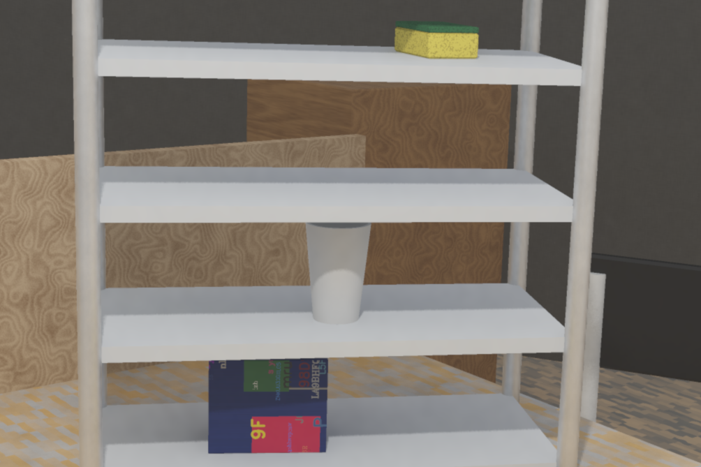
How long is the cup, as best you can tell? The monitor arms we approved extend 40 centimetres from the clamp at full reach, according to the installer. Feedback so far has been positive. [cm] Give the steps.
Distance from the camera ~ 136.3 cm
Edge pixels: (338, 222), (338, 324)
Apparent size = 324 - 222 = 102 px
Focal length ~ 1370 px
Actual size = distance from the camera * apparent size / focal length = 136.3 * 102 / 1370 = 10.1 cm
